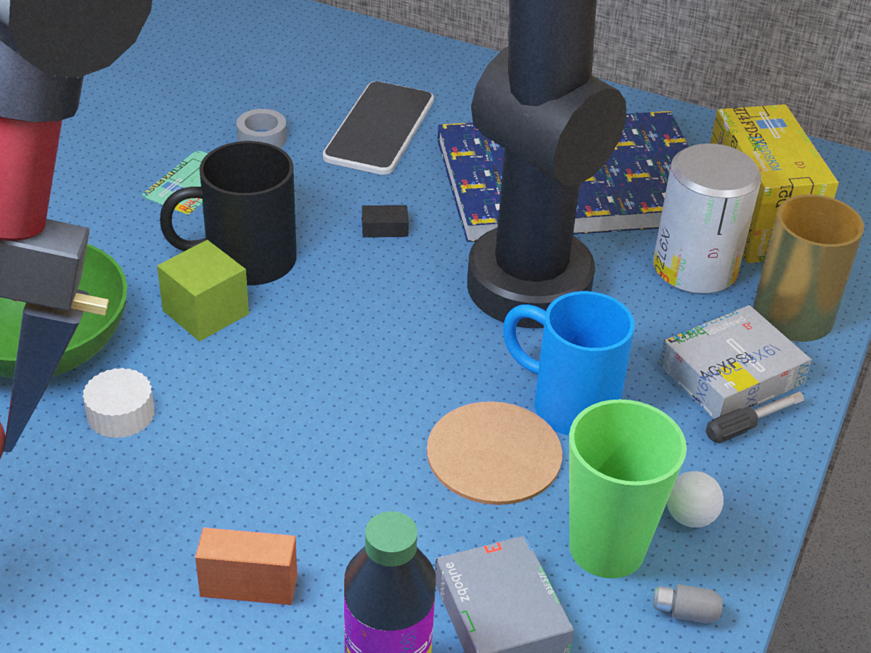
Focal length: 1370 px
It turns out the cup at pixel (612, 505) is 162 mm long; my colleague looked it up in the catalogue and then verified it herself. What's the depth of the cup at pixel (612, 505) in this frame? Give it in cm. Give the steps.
Real size = 16.2 cm (as stated)
Edges: (626, 576), (628, 400)
Apparent size = √((628 − 626)² + (576 − 400)²) = 176 px
Depth = focal length × real size ÷ apparent size = 1370 × 16.2 ÷ 176 = 126.1 cm
